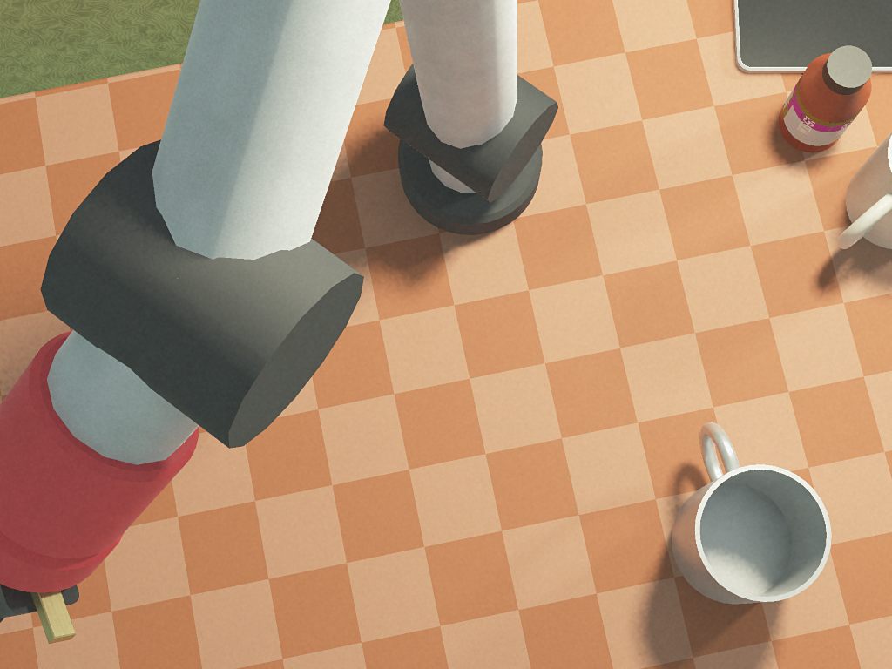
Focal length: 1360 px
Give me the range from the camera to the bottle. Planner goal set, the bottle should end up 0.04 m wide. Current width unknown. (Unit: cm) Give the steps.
Real span ≈ 4.6 cm
Edges: (799, 79), (855, 117)
Apparent span = √((855 - 799)² + (117 - 79)²) = 68 px
Depth = focal length · real span / apparent span = 1360 · 4.6 / 68 = 92.0 cm
